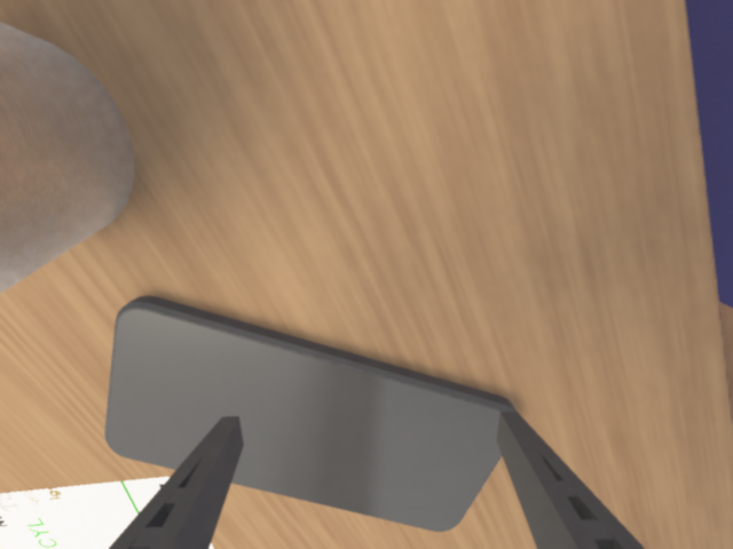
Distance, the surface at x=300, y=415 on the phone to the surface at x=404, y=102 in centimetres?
11.3 cm
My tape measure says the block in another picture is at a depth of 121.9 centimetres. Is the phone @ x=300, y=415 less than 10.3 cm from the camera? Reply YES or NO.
NO
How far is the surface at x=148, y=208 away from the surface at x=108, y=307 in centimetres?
4.2 cm
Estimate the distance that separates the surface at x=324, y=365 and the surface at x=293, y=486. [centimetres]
6.2 cm
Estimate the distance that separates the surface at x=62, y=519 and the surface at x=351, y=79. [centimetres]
22.9 cm
